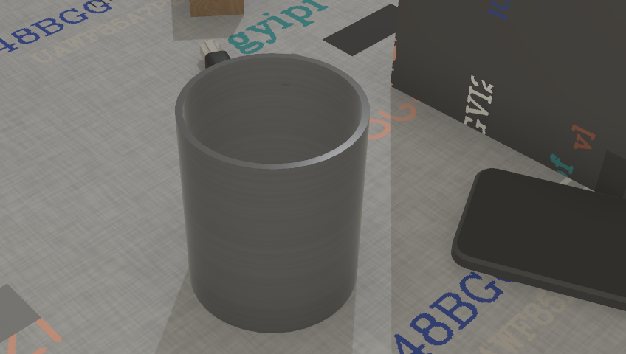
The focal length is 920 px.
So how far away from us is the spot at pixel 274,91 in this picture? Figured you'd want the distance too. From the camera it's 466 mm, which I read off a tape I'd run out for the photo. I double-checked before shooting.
466 mm
